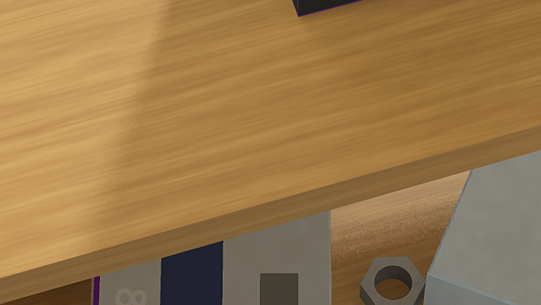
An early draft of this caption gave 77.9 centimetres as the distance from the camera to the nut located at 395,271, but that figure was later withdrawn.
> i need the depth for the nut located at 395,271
That's 88.4 centimetres.
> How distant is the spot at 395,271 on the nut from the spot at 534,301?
I'd say 5.7 centimetres.
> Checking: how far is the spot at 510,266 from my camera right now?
I'd say 85.5 centimetres.
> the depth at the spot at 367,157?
That's 62.8 centimetres.
